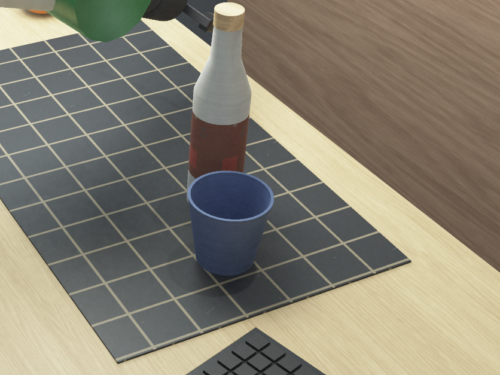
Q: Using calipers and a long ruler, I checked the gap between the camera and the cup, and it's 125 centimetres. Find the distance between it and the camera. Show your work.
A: Distance ≈ 125.0 cm (as stated)
Answer: 125.0 cm
